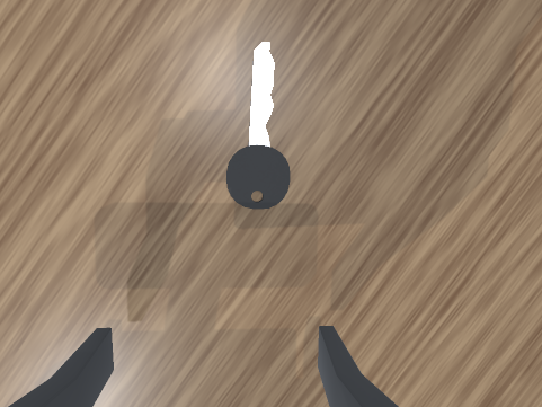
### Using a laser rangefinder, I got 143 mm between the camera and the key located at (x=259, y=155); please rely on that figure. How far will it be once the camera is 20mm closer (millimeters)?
123mm

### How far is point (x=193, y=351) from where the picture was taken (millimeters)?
152mm

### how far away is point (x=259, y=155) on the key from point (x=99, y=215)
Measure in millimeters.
57mm

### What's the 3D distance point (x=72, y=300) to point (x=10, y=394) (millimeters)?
40mm

